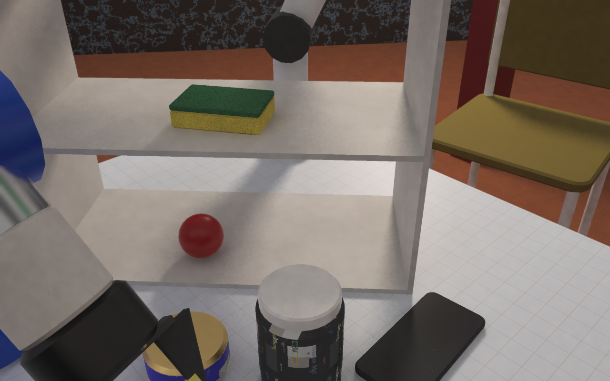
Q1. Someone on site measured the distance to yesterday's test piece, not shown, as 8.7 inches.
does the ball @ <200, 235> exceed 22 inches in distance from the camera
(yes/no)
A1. yes

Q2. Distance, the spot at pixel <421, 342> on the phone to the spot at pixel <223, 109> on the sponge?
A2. 12.9 inches

